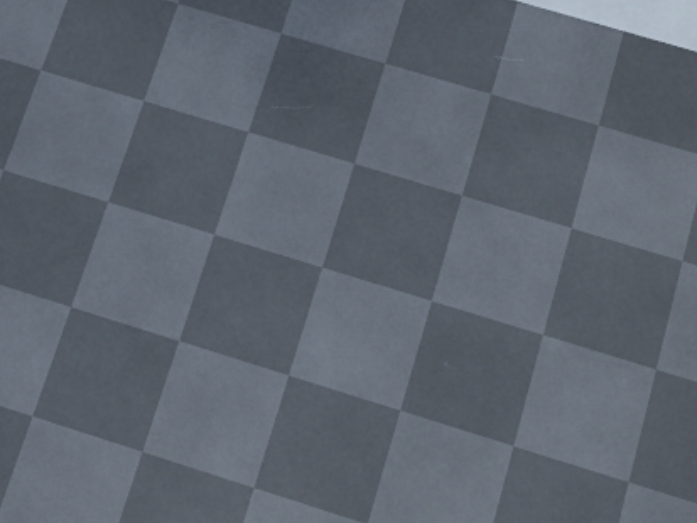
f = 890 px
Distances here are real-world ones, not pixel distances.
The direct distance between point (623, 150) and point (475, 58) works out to 3.1 inches.
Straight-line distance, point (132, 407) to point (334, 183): 5.2 inches.
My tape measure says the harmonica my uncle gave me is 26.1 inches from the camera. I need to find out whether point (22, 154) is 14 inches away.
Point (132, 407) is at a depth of 14.5 inches.
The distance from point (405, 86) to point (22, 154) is 6.9 inches.
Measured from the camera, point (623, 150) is 16.4 inches away.
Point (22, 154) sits 15.3 inches from the camera.
